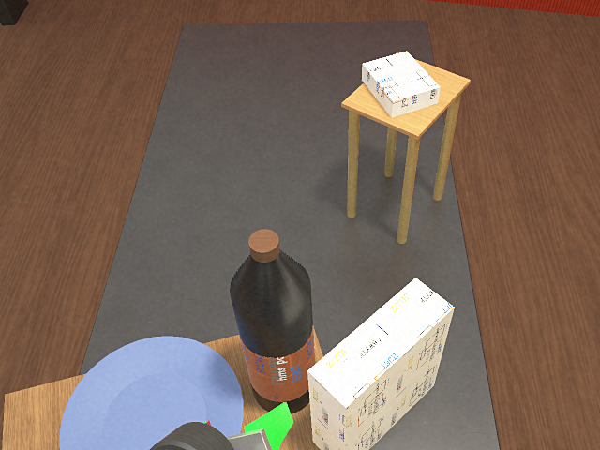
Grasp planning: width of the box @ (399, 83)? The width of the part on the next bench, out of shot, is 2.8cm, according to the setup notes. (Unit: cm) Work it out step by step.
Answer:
Distance from the camera ≈ 84.5 cm
Endpoints: (371, 92), (427, 75)
Span in pixels = √((427 − 371)² + (92 − 75)²) = 59 px
Focal length ≈ 620 px
Physical span = distance from the camera × span in pixels / focal length = 84.5 × 59 / 620 = 8.0 cm
